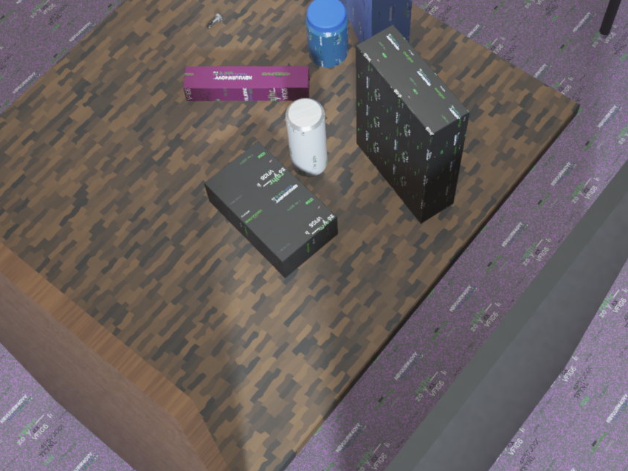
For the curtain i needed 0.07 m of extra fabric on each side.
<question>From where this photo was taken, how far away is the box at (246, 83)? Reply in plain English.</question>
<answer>Looks like 1.5 m.</answer>
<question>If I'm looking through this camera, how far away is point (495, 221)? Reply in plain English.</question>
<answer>I'd estimate 2.46 m.</answer>
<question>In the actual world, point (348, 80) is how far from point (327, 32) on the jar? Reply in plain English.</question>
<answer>That's roughly 0.1 m.</answer>
